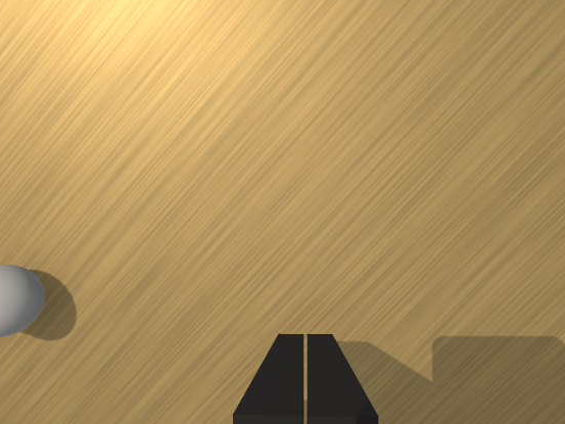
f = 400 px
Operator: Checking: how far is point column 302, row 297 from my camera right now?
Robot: 14.3 cm
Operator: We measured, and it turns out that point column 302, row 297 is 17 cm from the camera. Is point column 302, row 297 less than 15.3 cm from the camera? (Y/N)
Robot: N
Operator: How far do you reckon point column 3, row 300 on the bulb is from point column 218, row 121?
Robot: 10.2 cm
